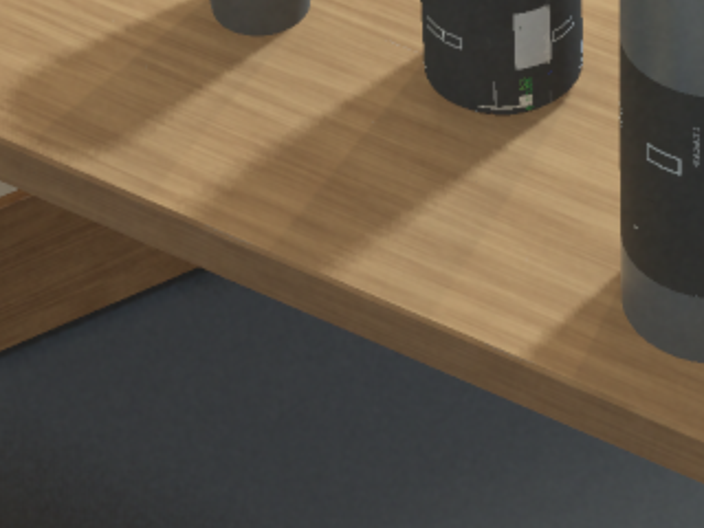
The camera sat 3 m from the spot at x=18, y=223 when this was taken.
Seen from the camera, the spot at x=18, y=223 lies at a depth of 3 m.
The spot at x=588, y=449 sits 2.98 m from the camera.
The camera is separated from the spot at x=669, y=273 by 1.74 m.
